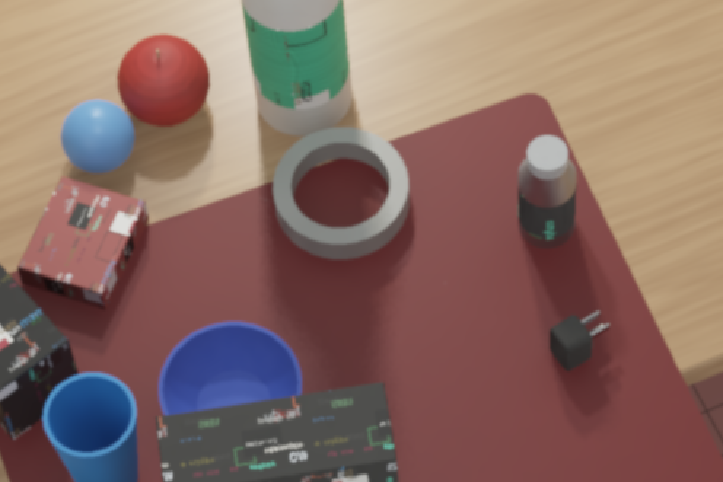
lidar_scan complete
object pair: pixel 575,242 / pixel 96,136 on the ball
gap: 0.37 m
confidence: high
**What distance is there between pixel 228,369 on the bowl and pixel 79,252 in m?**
0.14 m

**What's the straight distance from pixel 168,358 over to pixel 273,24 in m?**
0.26 m

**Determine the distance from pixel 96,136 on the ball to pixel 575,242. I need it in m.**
0.37 m

